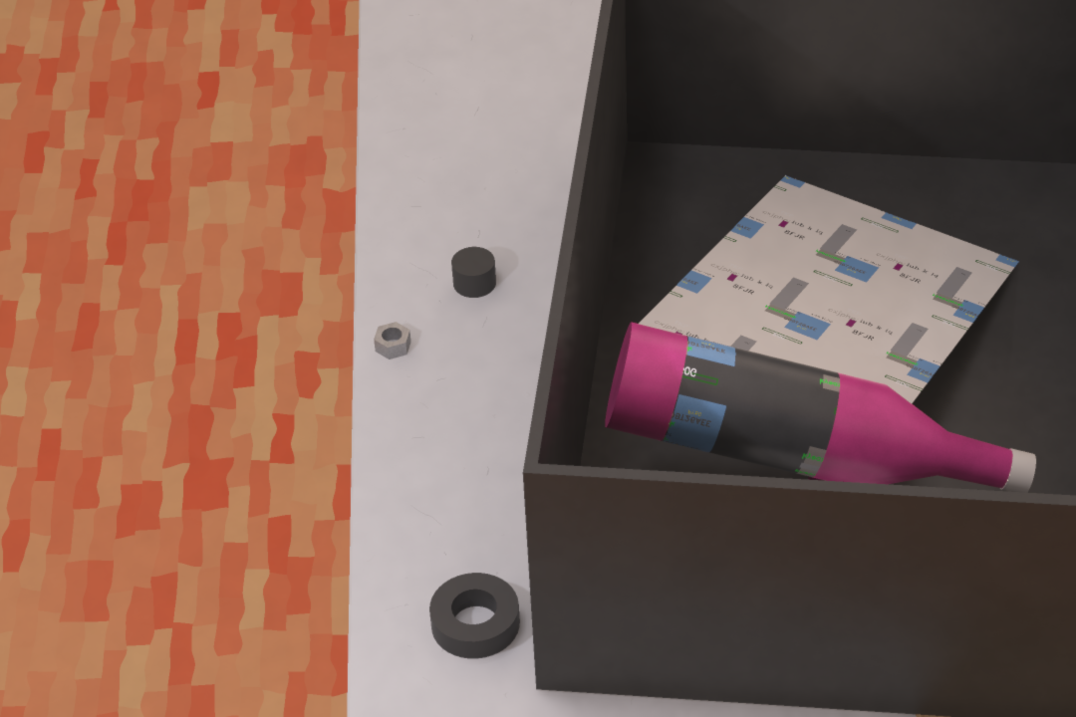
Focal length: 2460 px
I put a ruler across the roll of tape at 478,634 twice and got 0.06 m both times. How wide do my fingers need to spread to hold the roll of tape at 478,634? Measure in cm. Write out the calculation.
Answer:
True size ≈ 6.0 cm (as stated)
Answer: 6.0 cm
